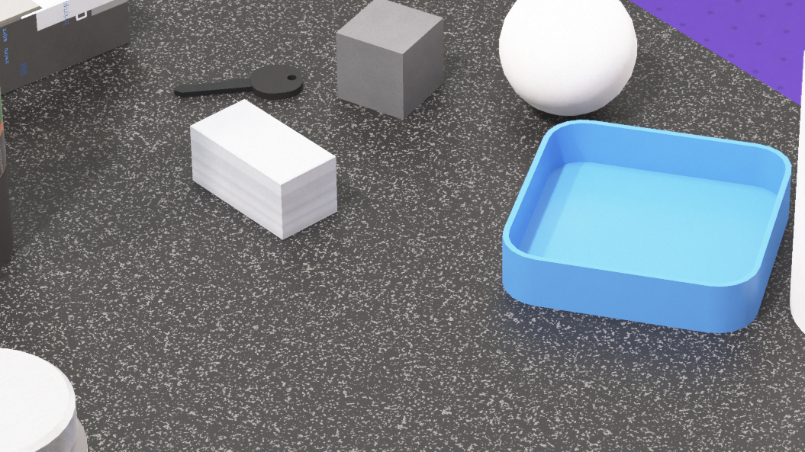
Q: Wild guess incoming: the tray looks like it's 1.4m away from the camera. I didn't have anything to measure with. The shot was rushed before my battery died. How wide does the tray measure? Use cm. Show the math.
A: Distance ≈ 142.1 cm
Opposite edges: (514, 204), (779, 245)
Apparent span = √((779 − 514)² + (245 − 204)²) = 268 px
Focal length ≈ 3660 px
True span = distance × apparent span / focal length = 142.1 × 268 / 3660 = 10.4 cm
